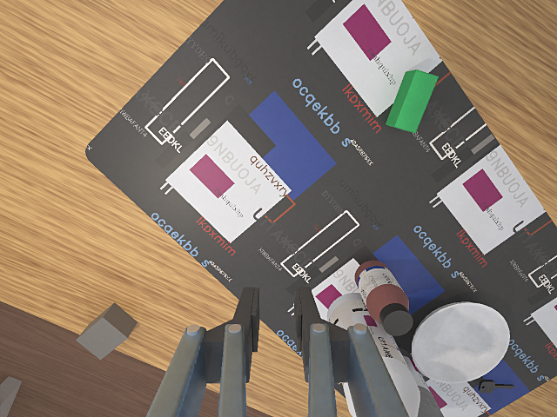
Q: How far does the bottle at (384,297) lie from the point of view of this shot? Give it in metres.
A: 0.355
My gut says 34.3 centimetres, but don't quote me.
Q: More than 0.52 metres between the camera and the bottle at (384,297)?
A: no
